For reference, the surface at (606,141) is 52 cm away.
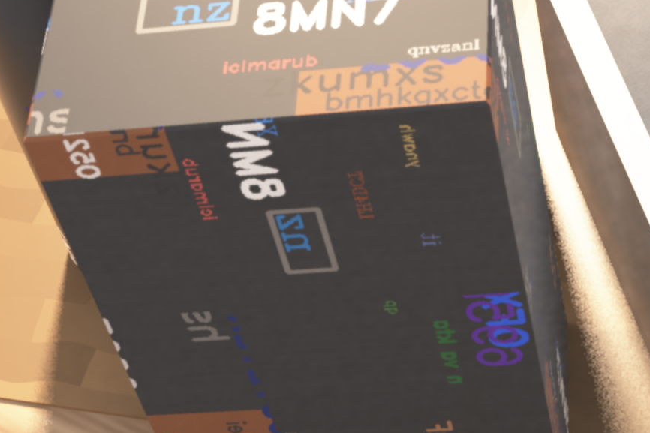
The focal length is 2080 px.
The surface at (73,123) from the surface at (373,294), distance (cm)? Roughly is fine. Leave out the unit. 8
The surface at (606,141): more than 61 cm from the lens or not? no
